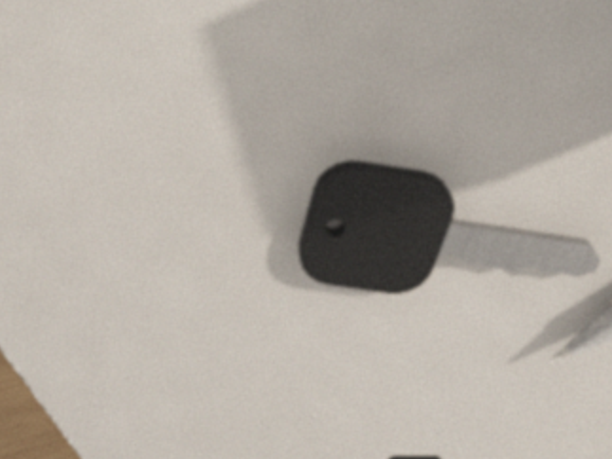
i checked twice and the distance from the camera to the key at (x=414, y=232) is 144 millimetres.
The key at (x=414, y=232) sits 144 millimetres from the camera.
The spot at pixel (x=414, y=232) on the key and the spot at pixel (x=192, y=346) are 54 millimetres apart.
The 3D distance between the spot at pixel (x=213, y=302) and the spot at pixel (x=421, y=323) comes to 45 millimetres.
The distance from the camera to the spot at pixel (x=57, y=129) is 128 millimetres.
